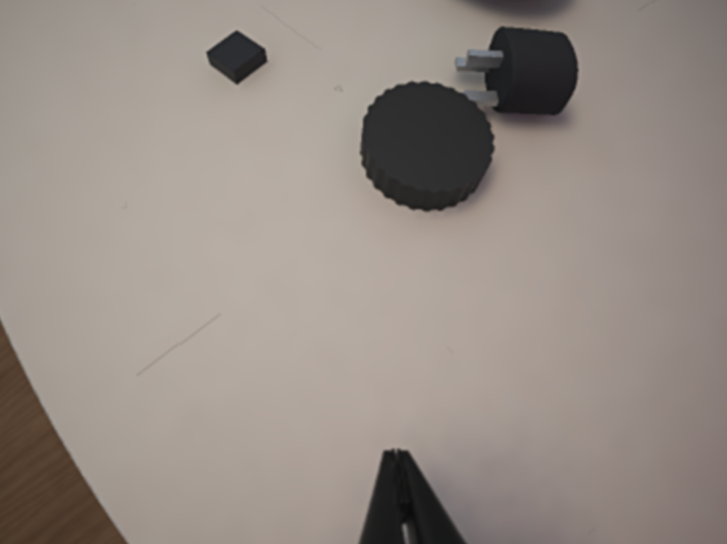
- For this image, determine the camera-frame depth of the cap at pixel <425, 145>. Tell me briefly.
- Around 21.2 centimetres.
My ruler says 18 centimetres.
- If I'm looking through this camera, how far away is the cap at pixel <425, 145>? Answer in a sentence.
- That's 18 centimetres.
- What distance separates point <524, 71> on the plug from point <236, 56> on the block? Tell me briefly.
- Straight line: 12 centimetres.
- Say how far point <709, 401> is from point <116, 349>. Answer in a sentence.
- I get 23.7 centimetres.
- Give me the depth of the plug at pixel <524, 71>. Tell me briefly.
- 17.5 centimetres from the camera.
